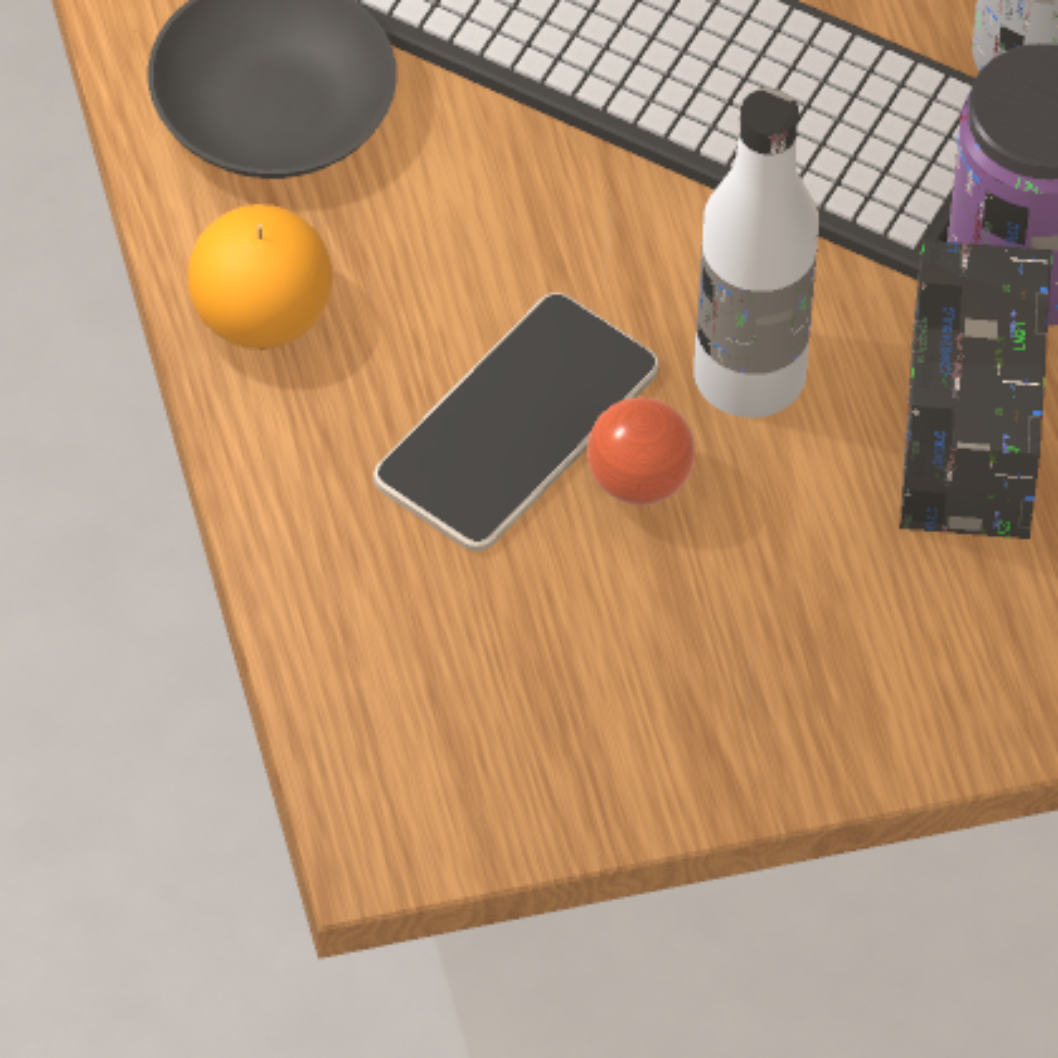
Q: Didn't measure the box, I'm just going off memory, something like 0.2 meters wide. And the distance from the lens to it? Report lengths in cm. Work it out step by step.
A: Real span ≈ 6.9 cm
Endpoints: (909, 384), (1042, 394)
Apparent span = √((1042 - 909)² + (394 - 384)²) = 133 px
Focal length ≈ 8940 px
Distance from the camera = focal length · real span / apparent span = 8940 · 6.9 / 133 = 463.8 cm
